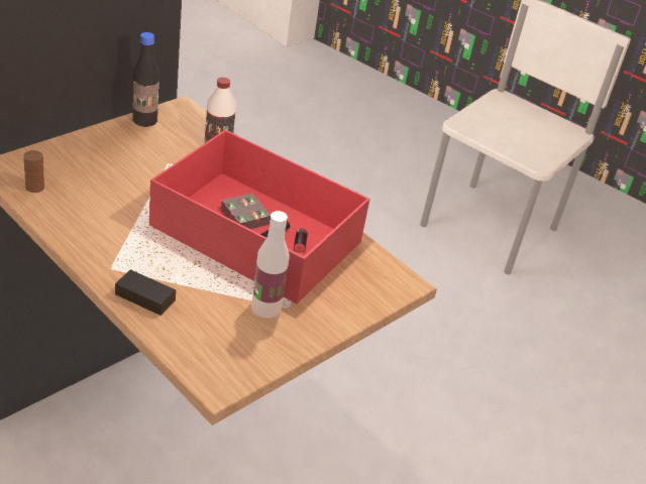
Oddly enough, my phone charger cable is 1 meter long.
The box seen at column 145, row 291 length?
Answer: 0.11 meters
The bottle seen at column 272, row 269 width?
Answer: 0.06 meters
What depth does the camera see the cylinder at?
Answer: 2.08 meters
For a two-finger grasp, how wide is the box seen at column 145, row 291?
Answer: 0.06 meters
